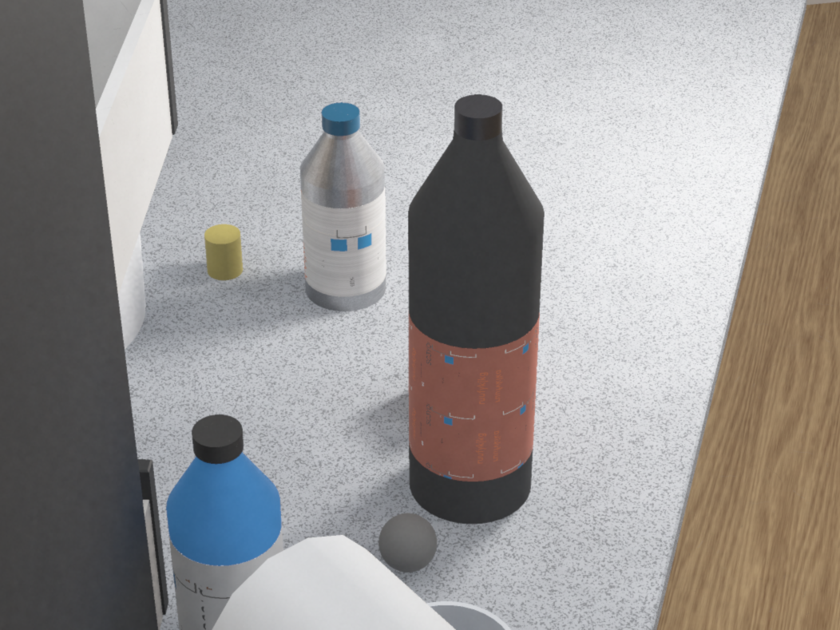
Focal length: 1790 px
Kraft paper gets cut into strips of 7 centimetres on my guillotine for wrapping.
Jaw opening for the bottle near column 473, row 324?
The bottle near column 473, row 324 has a width of 8.6 centimetres.

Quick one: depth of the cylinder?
The depth of the cylinder is 148.7 centimetres.

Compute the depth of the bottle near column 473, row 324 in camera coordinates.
Relative to the camera, the bottle near column 473, row 324 sits at a depth of 115.3 centimetres.

